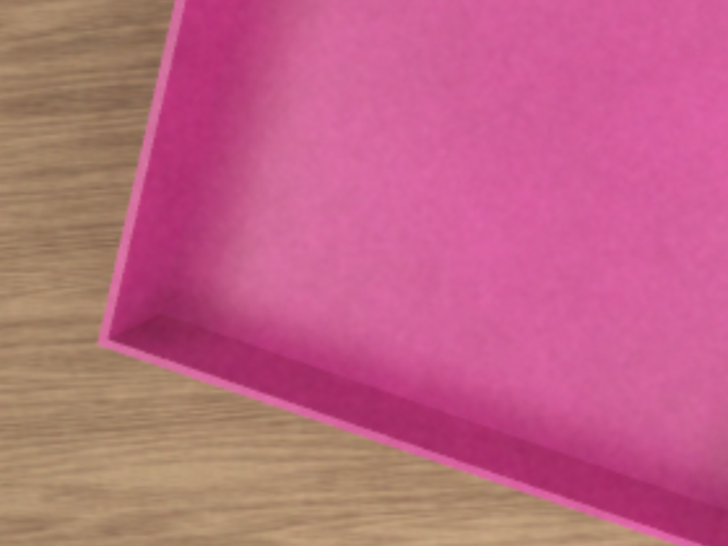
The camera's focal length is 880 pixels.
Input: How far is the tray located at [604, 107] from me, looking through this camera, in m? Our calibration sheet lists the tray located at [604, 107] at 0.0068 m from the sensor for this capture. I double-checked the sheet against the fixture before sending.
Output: About 0.34 m, going by the photo. Is 0.0068 m a typo?
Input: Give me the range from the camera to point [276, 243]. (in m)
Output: ~0.38 m
